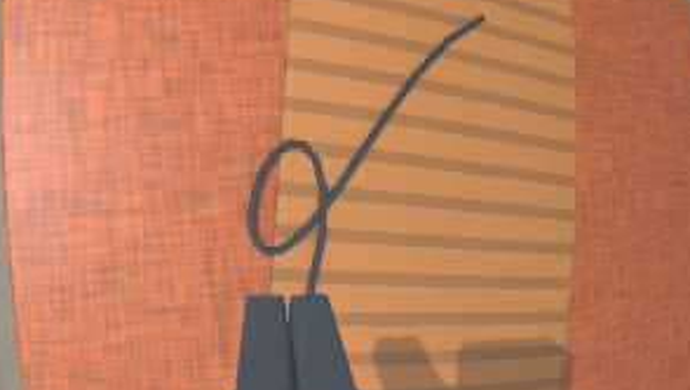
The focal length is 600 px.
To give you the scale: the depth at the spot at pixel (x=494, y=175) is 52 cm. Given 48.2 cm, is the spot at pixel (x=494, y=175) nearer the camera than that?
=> no
